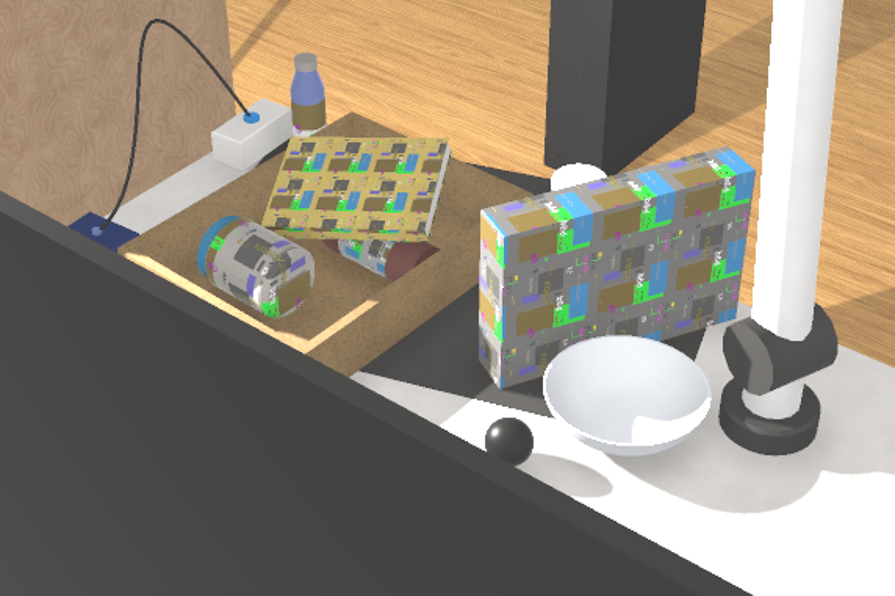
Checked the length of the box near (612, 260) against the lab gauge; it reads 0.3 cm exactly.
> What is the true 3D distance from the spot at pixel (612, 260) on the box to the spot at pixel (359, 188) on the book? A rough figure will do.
Approximately 0.3 meters.
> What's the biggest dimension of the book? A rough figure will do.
Approximately 0.2 meters.
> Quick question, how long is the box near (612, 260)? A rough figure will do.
I think there's been a mix-up: it looks like 0.3 meters, not 0.3 cm.
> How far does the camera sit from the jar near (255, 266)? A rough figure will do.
That's 1.8 meters.
